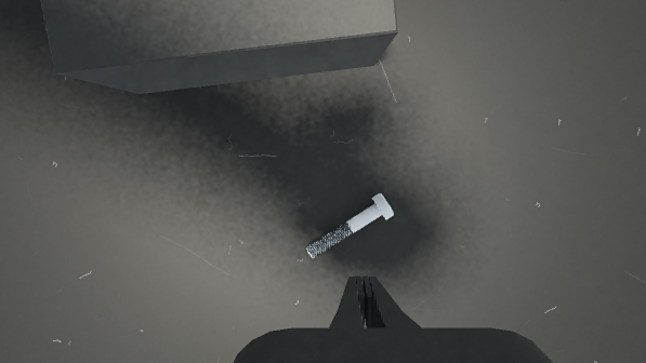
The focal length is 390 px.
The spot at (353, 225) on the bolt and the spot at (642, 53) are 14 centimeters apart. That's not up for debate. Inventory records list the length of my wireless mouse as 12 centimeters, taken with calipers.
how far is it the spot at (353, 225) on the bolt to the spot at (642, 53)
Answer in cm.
Straight line: 14 centimeters.
